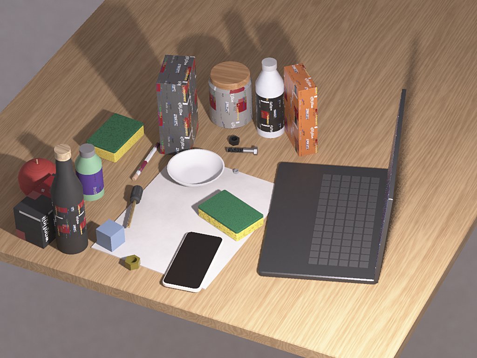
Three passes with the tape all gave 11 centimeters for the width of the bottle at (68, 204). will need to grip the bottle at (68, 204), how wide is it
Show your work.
True size ≈ 11.0 cm (your figure)
Answer: 11.0 cm
